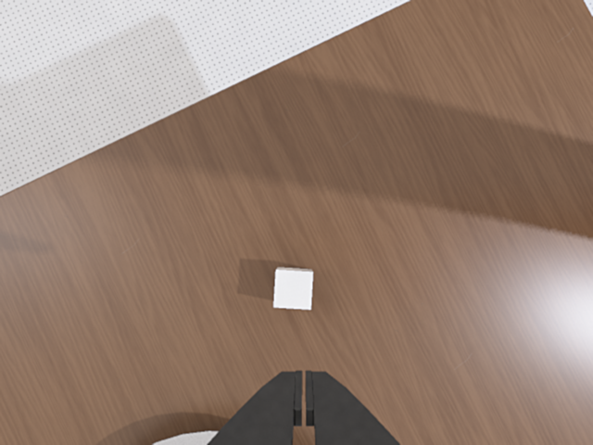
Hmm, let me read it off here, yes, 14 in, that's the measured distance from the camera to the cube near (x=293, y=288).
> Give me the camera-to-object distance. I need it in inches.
The camera is separated from the cube near (x=293, y=288) by 14 in.
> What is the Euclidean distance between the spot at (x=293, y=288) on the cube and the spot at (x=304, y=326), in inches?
Straight-line distance, the spot at (x=293, y=288) on the cube to the spot at (x=304, y=326): 2.3 in.
